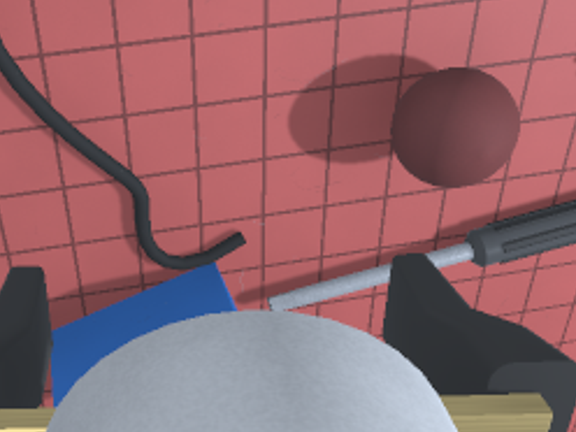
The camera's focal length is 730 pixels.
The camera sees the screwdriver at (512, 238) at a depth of 30.5 centimeters.
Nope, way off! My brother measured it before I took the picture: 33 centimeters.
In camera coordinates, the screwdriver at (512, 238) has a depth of 33 centimeters.
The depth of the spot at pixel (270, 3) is 25.6 centimeters.
